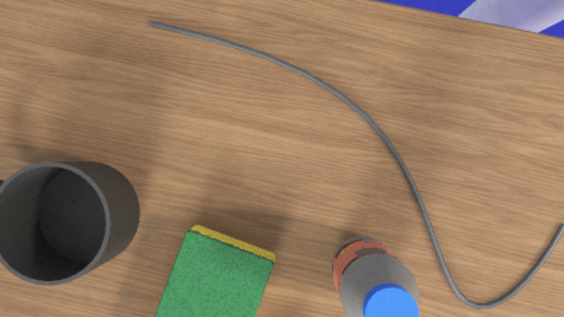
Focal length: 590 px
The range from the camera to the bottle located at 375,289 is 33.5cm.
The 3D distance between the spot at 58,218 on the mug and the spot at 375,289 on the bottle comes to 27.2cm.
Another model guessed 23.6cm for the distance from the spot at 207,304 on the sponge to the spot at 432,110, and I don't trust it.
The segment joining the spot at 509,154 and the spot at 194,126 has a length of 25.5cm.
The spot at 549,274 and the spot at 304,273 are 19.6cm apart.
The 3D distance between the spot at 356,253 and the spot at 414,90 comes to 14.8cm.
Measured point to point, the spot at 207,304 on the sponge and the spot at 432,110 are 23.2cm apart.
